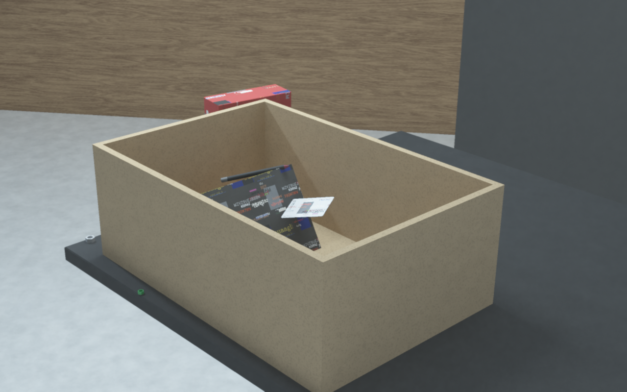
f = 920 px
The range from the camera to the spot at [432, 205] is 5.2 feet.
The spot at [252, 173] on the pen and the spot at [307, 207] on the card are 0.4 feet apart.
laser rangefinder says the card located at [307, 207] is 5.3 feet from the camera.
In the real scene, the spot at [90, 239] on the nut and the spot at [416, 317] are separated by 2.2 feet, point to point.
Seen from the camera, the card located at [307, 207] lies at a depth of 5.3 feet.
